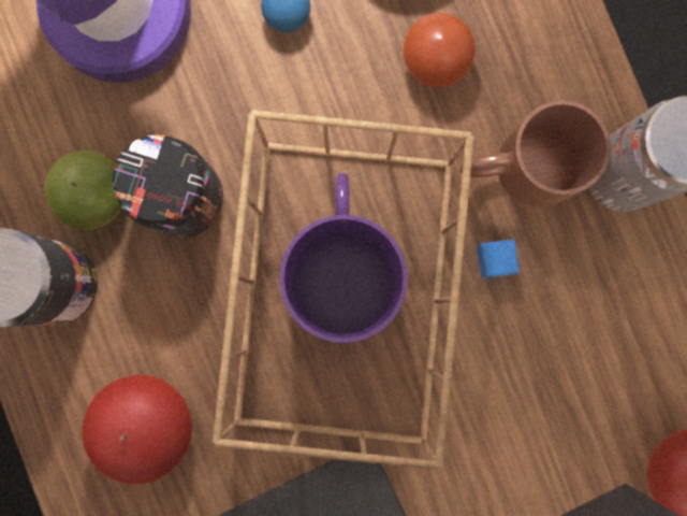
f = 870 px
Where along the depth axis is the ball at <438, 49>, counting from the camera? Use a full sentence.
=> The distance between the lens and the ball at <438, 49> is 65.4 cm.
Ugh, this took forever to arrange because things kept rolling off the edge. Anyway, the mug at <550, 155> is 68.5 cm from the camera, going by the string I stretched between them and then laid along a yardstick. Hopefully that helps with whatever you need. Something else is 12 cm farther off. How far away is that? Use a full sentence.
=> Going by the figure you gave, it's 80.5 cm.
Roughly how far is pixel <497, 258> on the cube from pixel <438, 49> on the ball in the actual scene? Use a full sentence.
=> In the real scene, pixel <497, 258> on the cube and pixel <438, 49> on the ball are separated by 16.2 cm, point to point.
